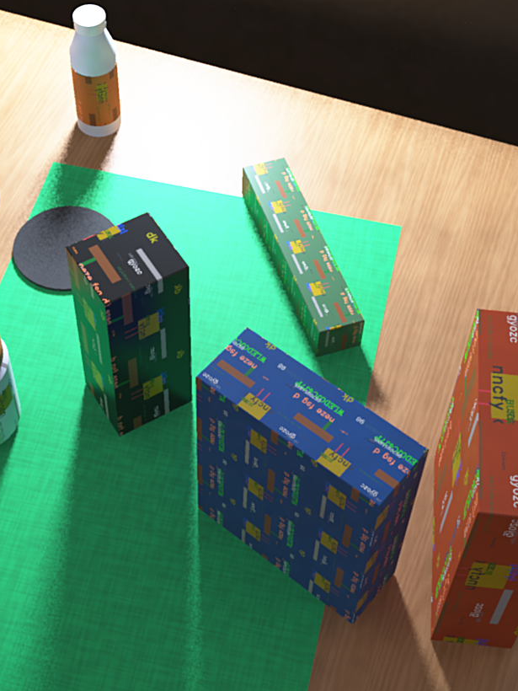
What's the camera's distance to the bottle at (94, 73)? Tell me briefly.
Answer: Close to 48 inches.
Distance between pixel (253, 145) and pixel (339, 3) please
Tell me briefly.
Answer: Around 8 inches.
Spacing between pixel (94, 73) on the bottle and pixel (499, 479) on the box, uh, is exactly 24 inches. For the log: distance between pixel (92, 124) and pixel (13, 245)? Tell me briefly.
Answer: It comes to 6 inches.
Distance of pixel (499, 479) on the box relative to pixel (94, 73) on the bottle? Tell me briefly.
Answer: It's 24 inches.
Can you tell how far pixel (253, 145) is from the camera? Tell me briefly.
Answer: The depth is 50 inches.
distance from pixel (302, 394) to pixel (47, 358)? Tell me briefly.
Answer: Straight line: 13 inches.
